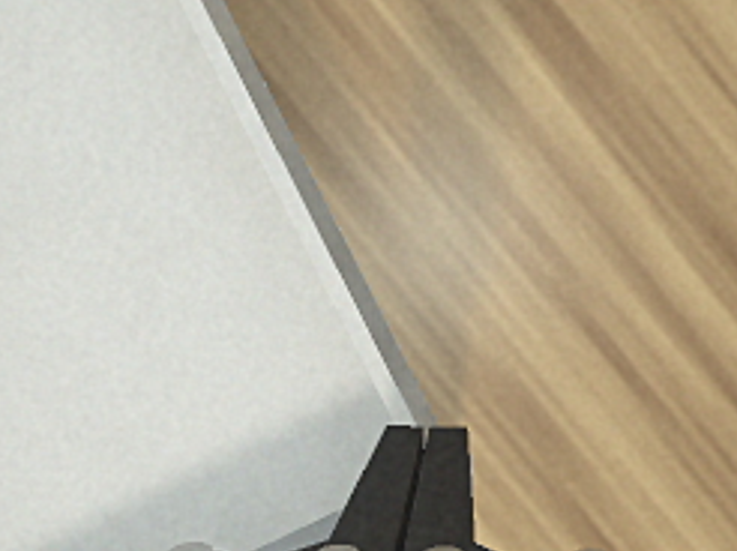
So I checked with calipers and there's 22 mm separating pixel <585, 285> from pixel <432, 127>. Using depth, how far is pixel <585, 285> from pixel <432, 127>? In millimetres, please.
22 mm.
